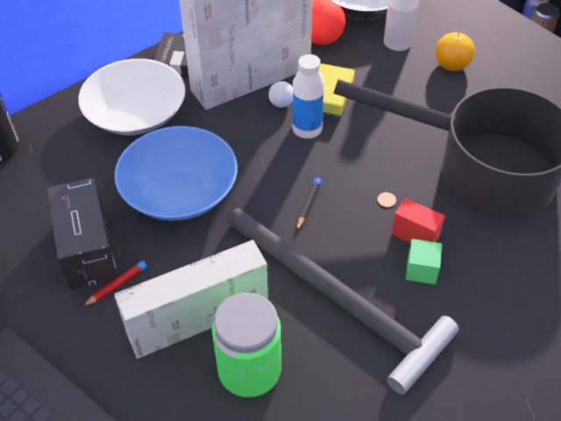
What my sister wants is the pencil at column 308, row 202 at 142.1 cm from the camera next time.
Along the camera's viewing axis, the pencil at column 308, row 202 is 106.8 cm out.
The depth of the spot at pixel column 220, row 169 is 109.3 cm.
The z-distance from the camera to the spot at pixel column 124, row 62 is 120.8 cm.
